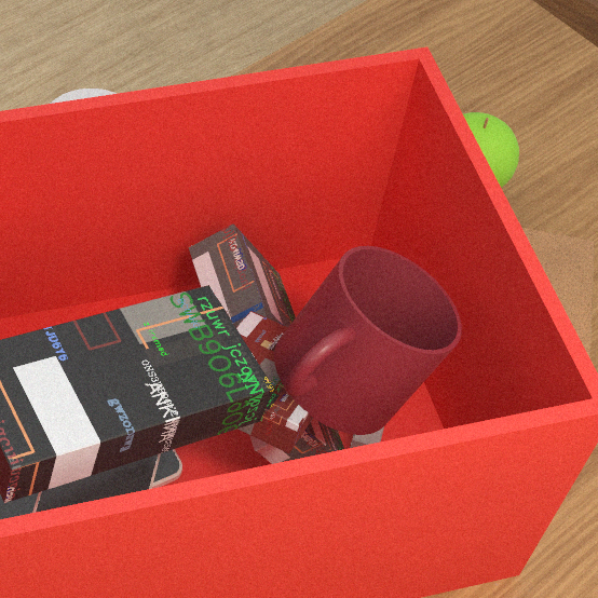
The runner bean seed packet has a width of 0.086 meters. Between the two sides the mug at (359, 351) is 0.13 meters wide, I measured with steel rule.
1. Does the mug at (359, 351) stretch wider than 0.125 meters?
Yes
